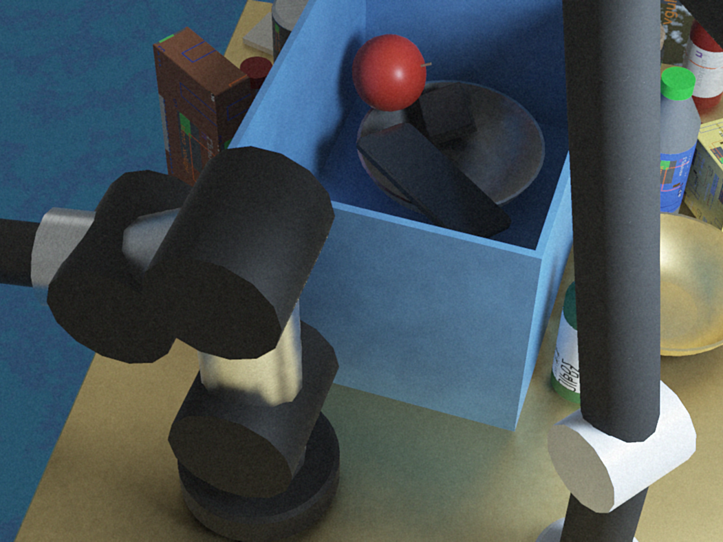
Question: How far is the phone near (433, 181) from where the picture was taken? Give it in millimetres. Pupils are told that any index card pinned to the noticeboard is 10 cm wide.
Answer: Somewhere near 1340mm.

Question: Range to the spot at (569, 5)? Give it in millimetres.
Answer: 796mm, roughly.

